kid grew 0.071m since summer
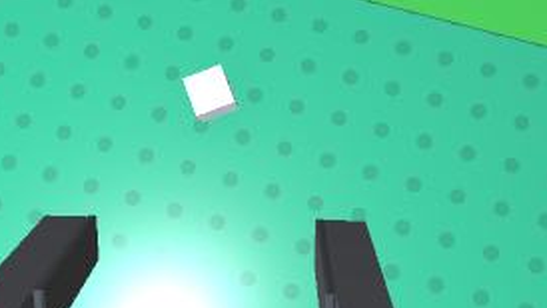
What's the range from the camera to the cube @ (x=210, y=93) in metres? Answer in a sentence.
It's about 0.358m away.

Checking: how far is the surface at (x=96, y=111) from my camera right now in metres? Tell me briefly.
0.383m.

